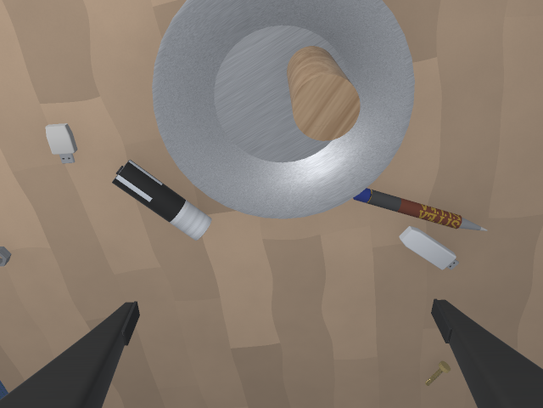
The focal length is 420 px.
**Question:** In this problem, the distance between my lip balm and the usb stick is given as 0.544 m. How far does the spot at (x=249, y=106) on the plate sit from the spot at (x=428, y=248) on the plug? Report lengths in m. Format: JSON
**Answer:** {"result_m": 0.158}

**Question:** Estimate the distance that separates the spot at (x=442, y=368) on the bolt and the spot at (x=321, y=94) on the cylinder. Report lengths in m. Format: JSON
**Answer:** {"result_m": 0.282}

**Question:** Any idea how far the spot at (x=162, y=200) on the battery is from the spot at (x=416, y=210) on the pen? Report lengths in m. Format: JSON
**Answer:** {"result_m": 0.164}

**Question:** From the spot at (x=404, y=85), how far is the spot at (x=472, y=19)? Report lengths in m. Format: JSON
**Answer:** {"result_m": 0.052}

